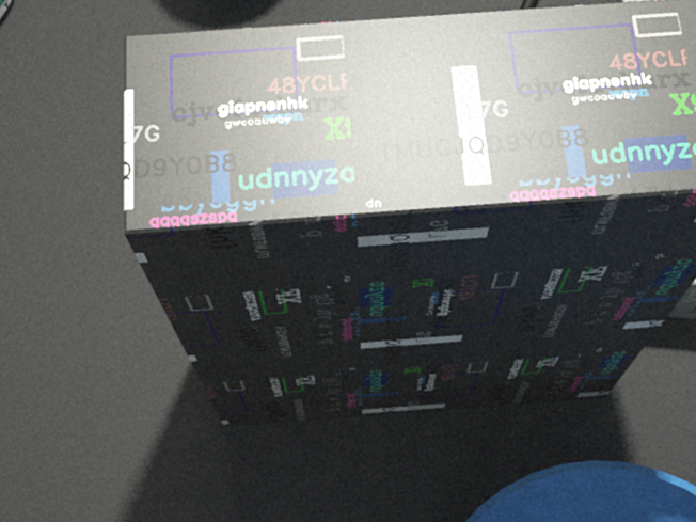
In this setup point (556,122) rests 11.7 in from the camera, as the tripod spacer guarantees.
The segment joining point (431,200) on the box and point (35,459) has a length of 10.6 in.
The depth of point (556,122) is 11.7 in.
